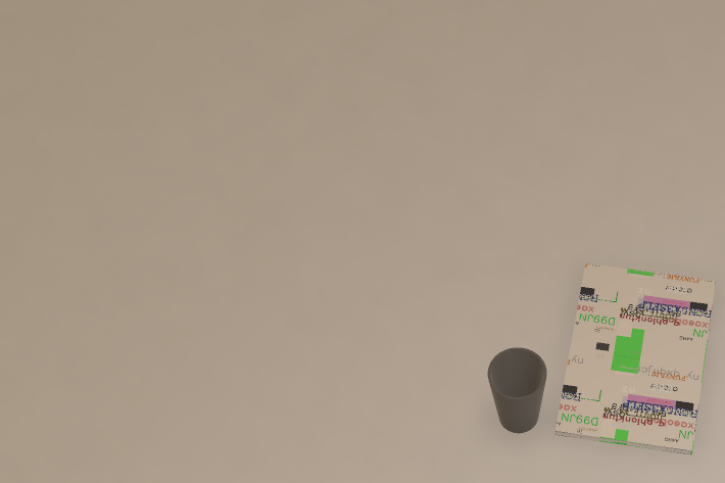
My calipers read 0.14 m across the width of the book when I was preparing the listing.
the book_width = 0.14 m
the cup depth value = 1.84 m
